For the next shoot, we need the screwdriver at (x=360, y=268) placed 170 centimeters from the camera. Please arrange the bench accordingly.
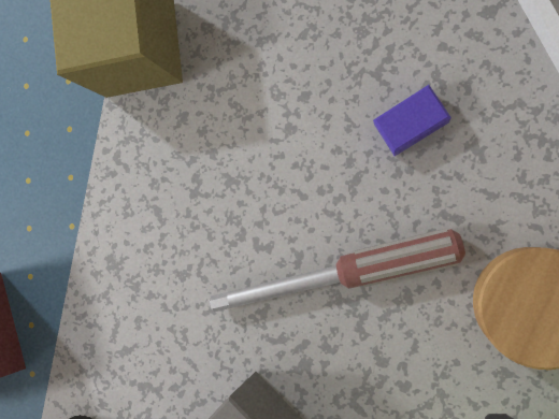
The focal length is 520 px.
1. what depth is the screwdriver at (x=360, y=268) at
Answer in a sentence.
Its depth is about 23.8 centimeters.
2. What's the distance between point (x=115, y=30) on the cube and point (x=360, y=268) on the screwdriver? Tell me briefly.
Approximately 15.6 centimeters.
